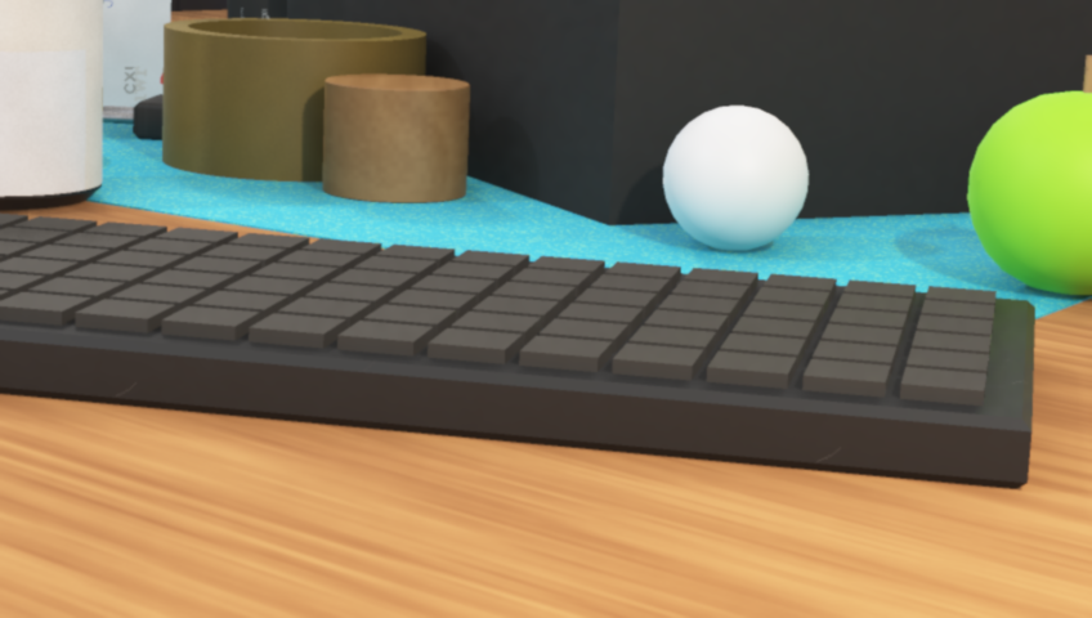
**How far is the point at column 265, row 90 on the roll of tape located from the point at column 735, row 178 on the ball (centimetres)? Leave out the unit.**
19.4

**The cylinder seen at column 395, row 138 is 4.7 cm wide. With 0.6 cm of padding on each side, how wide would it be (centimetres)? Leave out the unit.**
5.9

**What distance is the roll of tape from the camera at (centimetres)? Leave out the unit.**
79

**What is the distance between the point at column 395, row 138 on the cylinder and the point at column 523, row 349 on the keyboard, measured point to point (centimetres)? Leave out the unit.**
29.3

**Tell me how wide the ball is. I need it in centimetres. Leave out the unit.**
4.1

